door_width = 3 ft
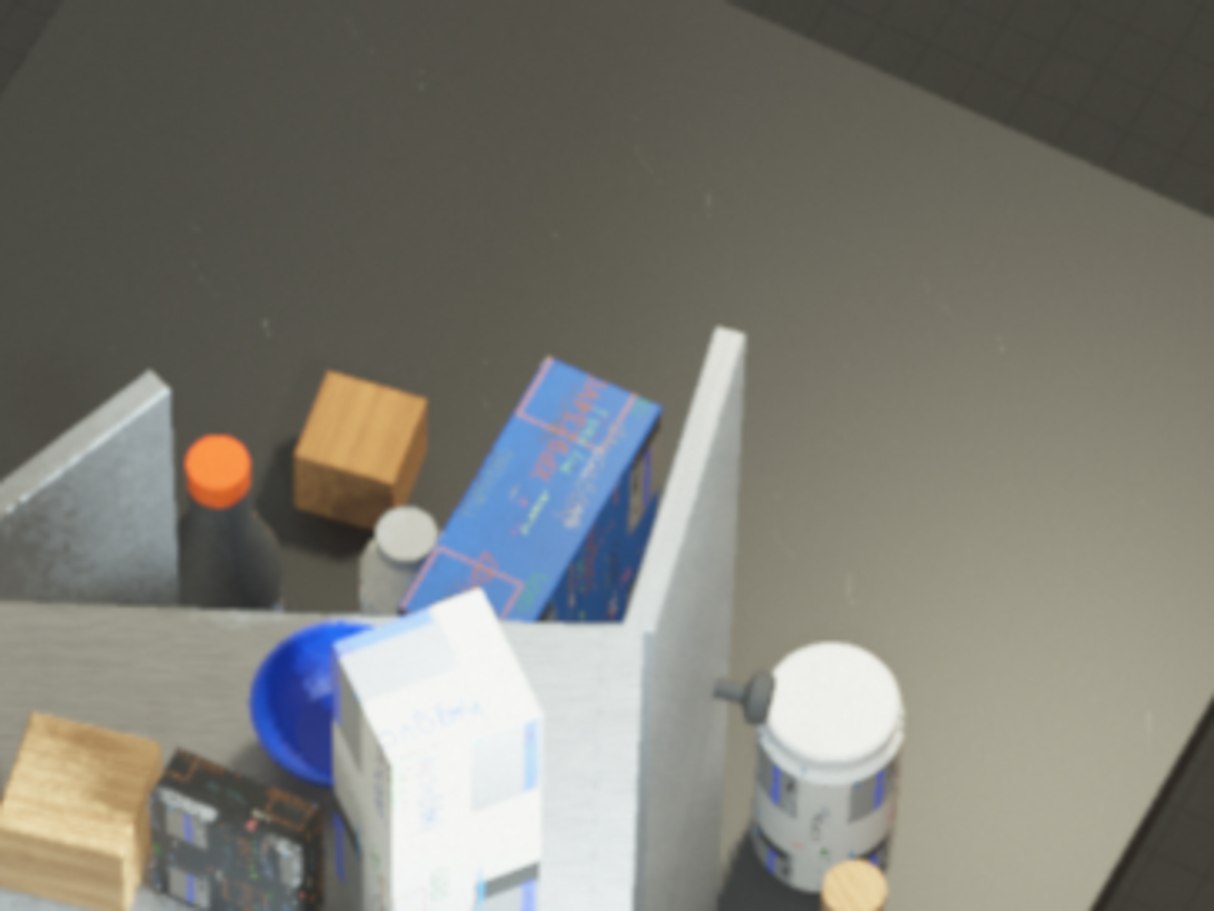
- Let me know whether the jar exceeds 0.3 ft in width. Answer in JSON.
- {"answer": false}
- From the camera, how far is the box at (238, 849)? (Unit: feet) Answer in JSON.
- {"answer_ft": 14.8}
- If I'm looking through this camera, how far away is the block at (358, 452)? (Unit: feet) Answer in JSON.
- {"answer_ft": 17.3}
